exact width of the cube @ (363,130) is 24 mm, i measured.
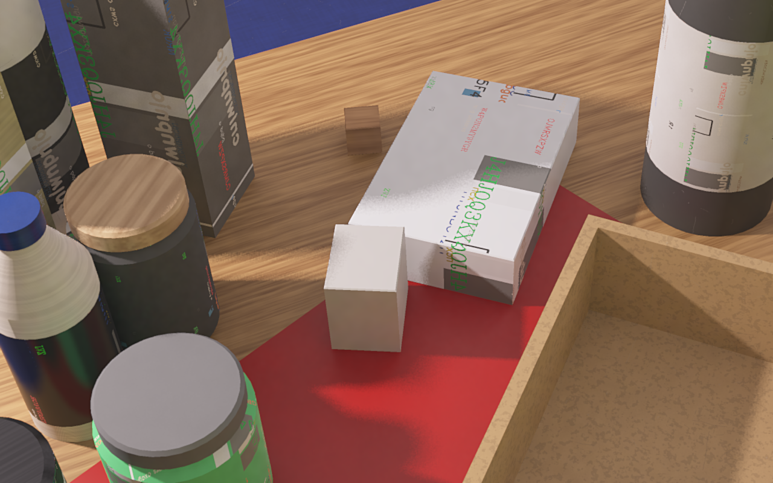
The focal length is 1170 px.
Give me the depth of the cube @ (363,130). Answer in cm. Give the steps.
Actual size = 2.4 cm (given)
Endpoints: (345, 131), (379, 128)
Size in the image = sqrt((379 - 345)**2 + (131 - 128)**2) = 34 px
Depth = focal length * actual size / size in the image = 1170 * 2.4 / 34 = 82.6 cm
